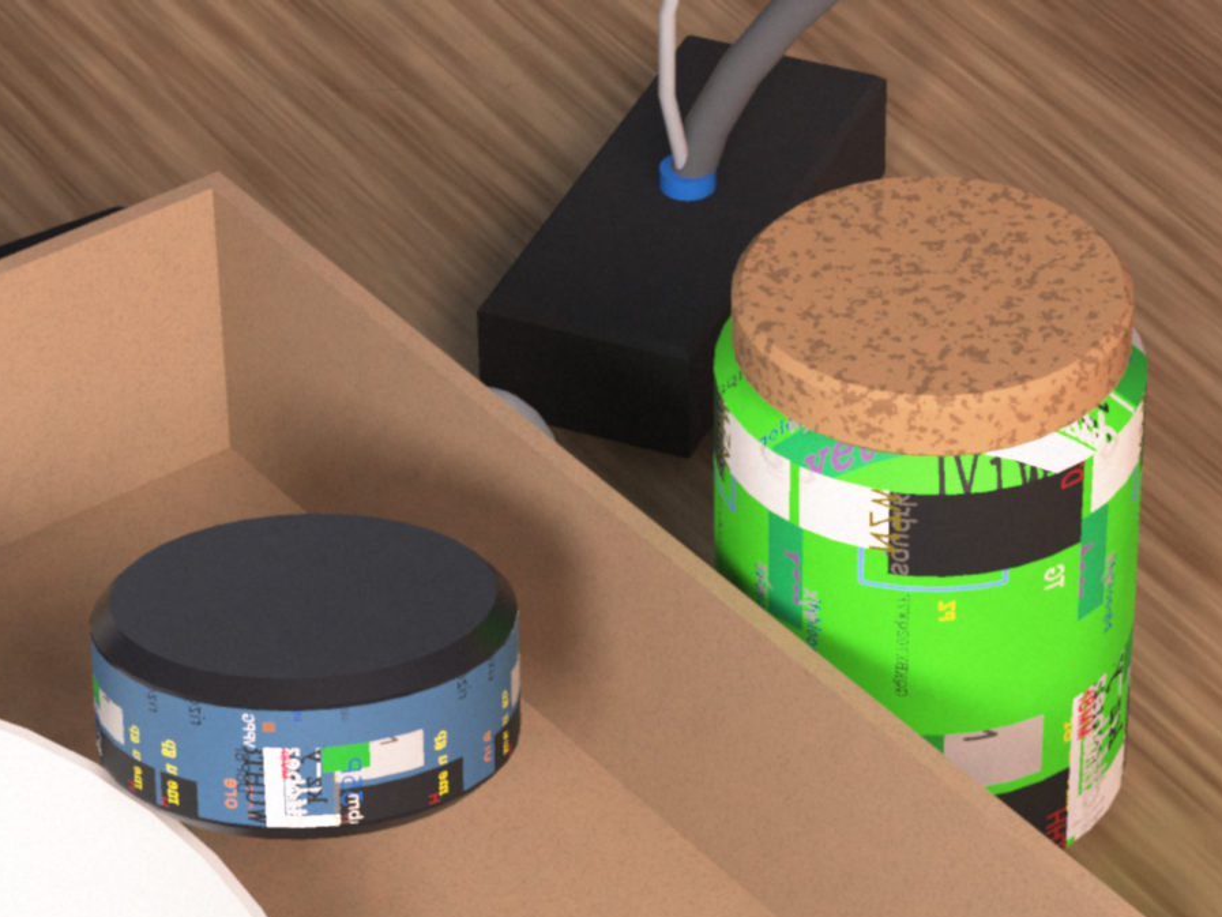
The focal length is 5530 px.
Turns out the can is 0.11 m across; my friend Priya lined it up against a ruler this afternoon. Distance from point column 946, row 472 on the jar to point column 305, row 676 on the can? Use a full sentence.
Going straight from point column 305, row 676 on the can to point column 946, row 472 on the jar covers 0.17 m.
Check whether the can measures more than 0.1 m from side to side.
Yes
